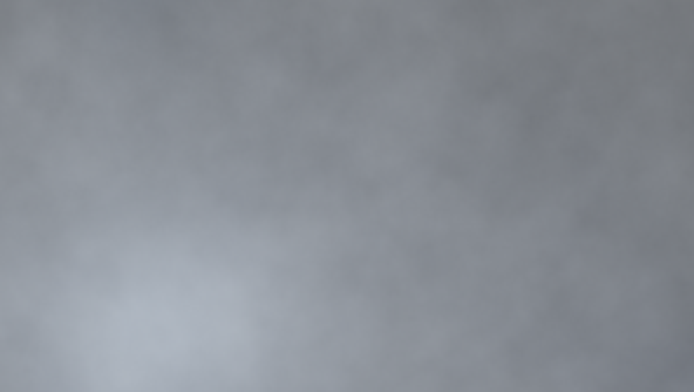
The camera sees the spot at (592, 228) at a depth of 16 inches.
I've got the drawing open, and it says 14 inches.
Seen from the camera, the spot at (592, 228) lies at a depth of 14 inches.
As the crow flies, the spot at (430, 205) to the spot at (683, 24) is 4 inches.
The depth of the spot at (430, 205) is 14 inches.
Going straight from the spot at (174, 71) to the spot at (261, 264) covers 3 inches.
